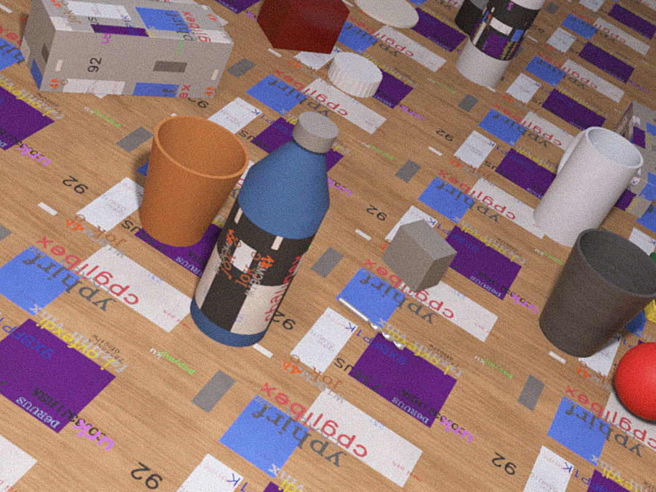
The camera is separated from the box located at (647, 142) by 53 inches.
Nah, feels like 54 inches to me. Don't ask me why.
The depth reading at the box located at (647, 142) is 53 inches.
